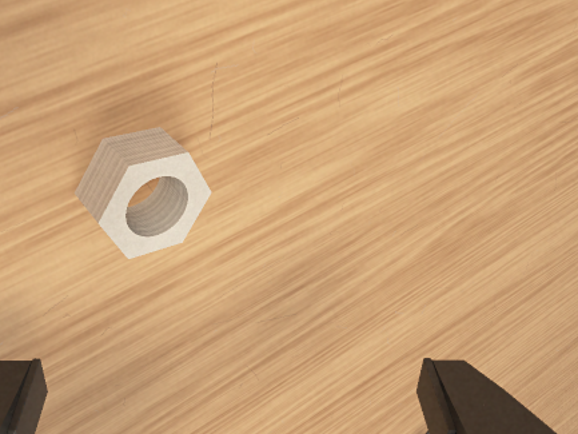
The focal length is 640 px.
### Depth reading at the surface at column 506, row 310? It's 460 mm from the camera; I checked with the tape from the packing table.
460 mm.

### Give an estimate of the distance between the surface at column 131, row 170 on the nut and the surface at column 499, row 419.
107 mm.

